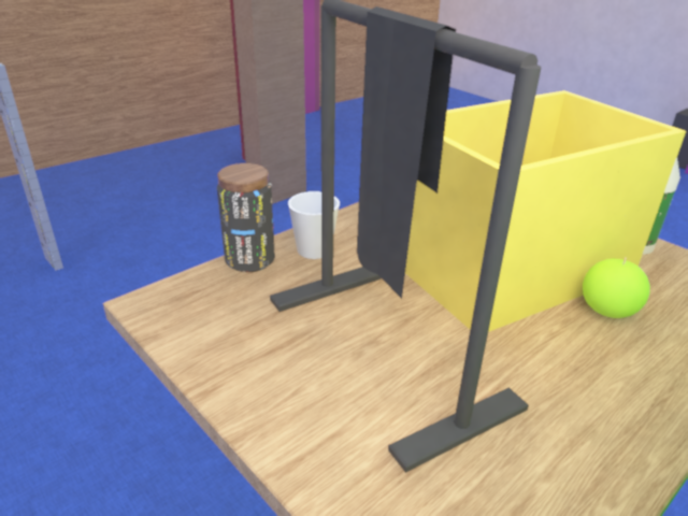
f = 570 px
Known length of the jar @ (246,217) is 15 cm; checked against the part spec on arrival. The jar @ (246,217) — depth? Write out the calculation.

Real size = 15.0 cm (given)
Endpoints: (243, 163), (248, 272)
Apparent size = √((248 − 243)² + (272 − 163)²) = 109 px
Distance = focal length × real size / apparent size = 570 × 15.0 / 109 = 78.4 cm
